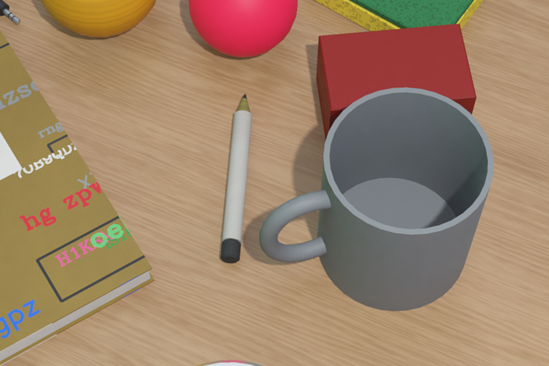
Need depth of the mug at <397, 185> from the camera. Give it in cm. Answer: around 71.3 cm
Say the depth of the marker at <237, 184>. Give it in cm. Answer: around 70.5 cm
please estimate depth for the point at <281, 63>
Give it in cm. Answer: around 76 cm
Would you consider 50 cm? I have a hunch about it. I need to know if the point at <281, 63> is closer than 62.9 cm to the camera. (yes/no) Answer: no
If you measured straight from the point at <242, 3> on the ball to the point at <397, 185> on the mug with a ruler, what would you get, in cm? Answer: around 13.9 cm
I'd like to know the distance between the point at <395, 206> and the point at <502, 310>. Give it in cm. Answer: around 8.6 cm
